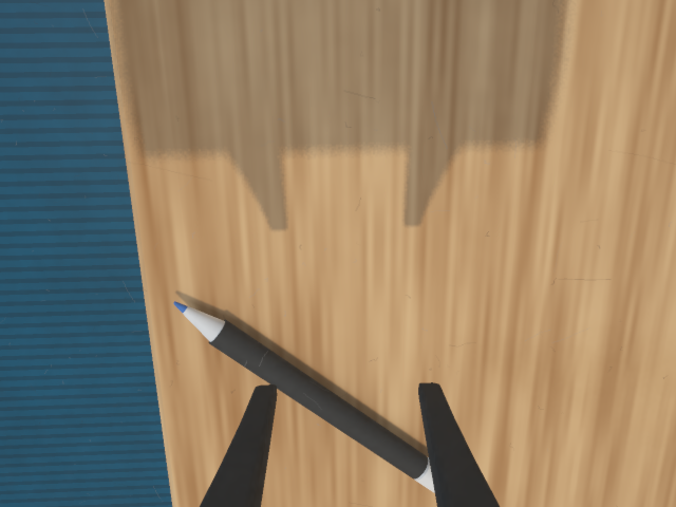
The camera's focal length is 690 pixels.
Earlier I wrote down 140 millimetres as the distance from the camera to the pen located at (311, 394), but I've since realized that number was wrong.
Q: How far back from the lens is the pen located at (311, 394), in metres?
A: The z-distance from the camera to the pen located at (311, 394) is 0.233m.
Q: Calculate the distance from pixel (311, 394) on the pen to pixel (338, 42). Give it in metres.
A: Between pixel (311, 394) on the pen and pixel (338, 42), the distance is 0.114m.
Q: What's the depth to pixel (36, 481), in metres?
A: The camera sees pixel (36, 481) at a depth of 1.072m.
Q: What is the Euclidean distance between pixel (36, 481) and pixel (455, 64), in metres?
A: The straight-line distance between pixel (36, 481) and pixel (455, 64) is 1.081m.
